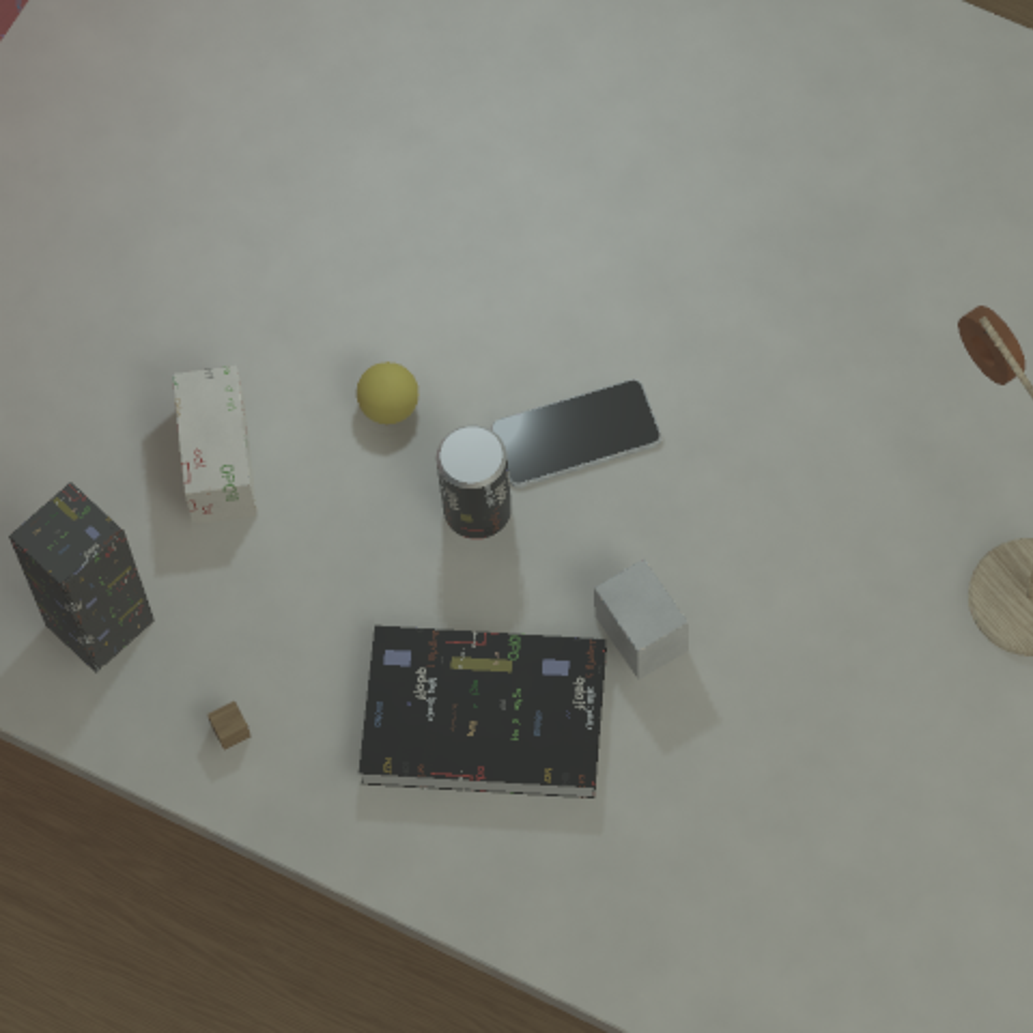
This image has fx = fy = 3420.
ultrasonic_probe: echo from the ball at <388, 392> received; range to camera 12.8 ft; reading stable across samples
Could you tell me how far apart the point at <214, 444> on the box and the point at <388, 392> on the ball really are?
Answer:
0.7 ft
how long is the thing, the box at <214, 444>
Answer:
0.6 ft
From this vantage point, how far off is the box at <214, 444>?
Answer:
12.7 ft
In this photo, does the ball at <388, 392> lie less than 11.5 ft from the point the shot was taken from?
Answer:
no
